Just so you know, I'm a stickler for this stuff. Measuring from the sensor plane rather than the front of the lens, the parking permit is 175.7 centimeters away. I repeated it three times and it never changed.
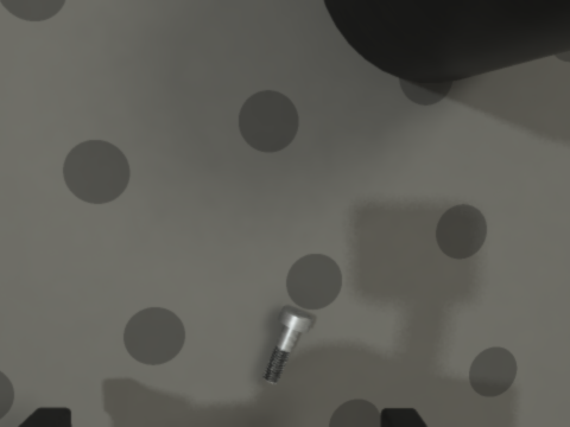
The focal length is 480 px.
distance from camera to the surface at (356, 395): 18 centimeters
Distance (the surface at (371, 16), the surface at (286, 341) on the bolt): 10.5 centimeters
